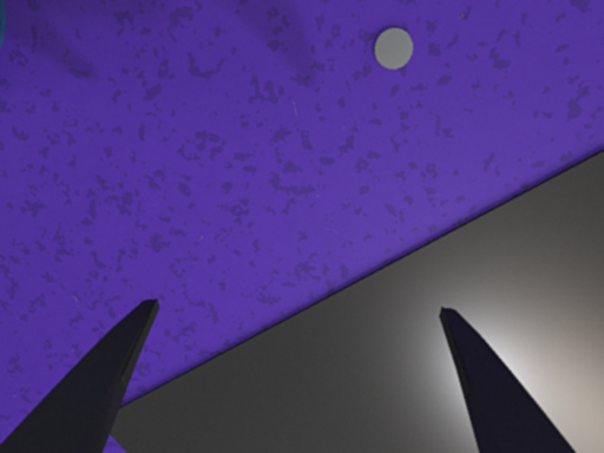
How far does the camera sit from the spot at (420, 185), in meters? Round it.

0.24 metres

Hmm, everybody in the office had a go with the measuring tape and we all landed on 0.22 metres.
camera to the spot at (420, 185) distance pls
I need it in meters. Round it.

0.22 metres

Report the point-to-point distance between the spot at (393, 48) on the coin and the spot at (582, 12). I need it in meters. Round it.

0.08 metres

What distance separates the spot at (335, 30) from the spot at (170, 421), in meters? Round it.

0.25 metres

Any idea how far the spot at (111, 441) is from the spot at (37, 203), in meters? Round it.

0.16 metres

